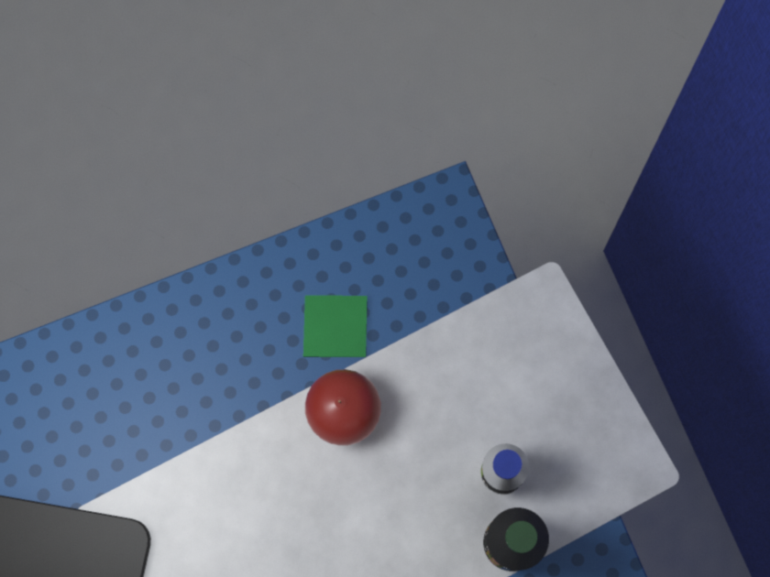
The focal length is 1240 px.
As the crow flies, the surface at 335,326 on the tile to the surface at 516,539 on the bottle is 0.362 m.
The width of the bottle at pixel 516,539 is 0.067 m.
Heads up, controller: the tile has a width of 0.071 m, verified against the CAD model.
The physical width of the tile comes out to 0.071 m.
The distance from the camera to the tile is 1.434 m.
